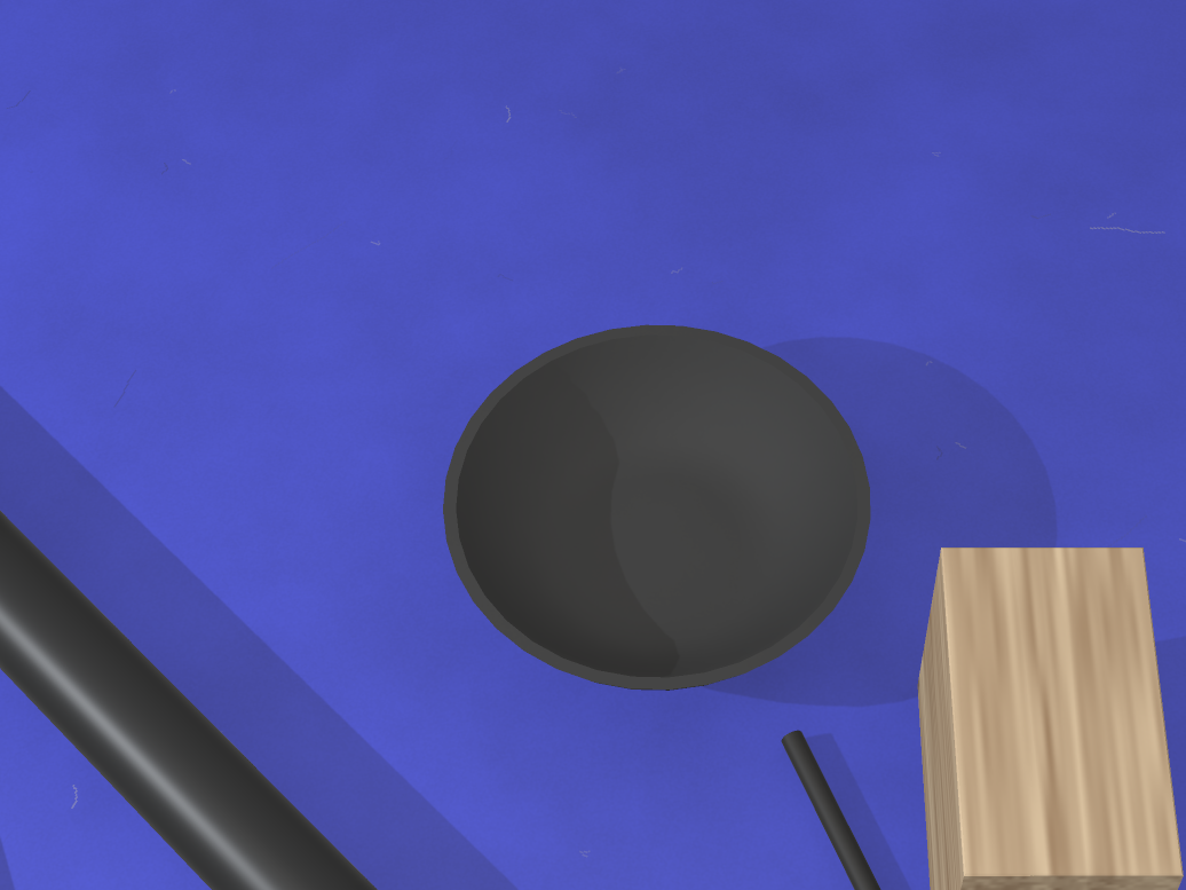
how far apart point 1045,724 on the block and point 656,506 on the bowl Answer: roughly 131 millimeters
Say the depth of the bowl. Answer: roughly 601 millimeters
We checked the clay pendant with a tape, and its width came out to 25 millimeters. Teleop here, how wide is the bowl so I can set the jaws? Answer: roughly 97 millimeters
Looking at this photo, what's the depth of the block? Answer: roughly 503 millimeters
